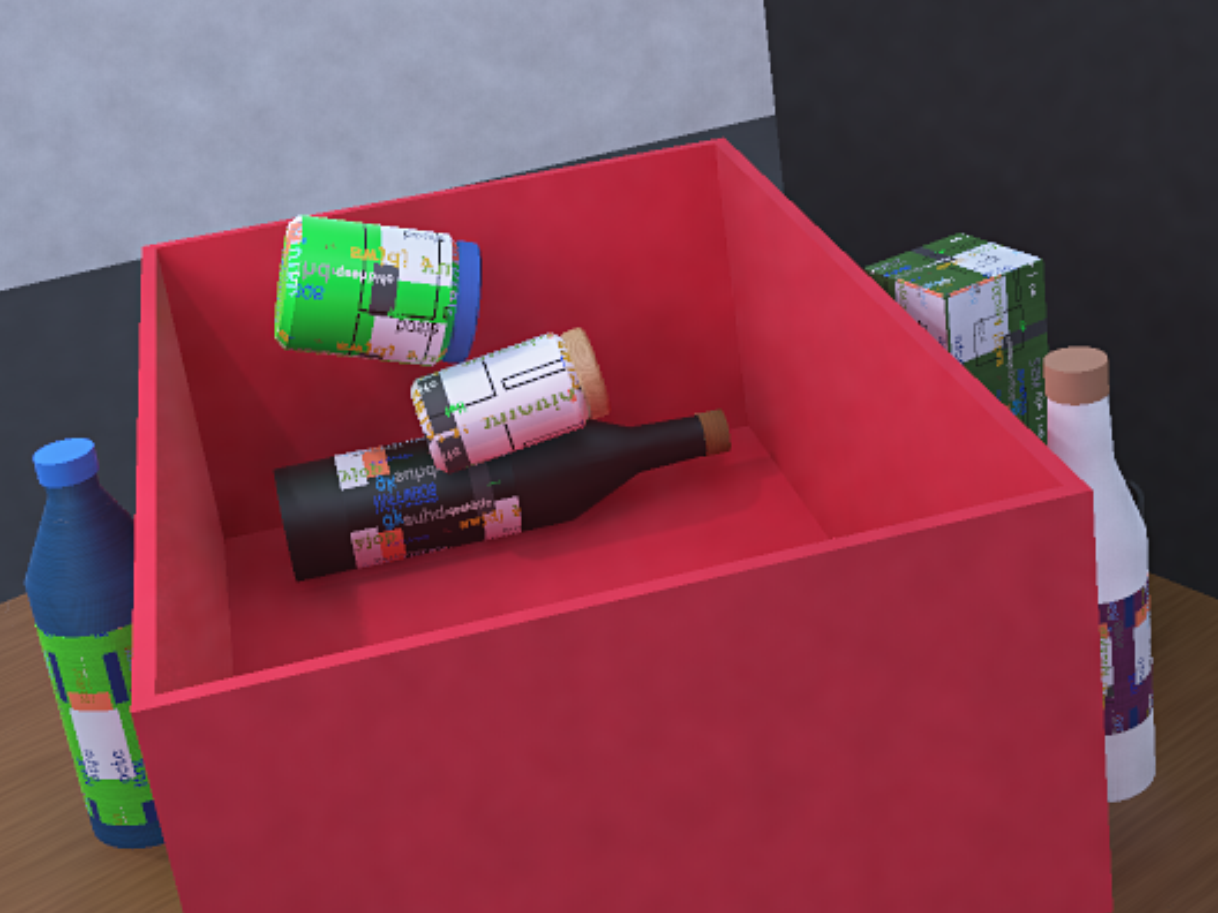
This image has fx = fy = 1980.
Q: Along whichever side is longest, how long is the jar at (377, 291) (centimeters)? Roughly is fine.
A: 12 centimetres
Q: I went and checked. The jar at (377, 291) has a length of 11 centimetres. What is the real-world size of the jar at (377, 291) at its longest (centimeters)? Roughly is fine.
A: 11 centimetres
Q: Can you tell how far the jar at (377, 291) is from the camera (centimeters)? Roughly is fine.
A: 111 centimetres
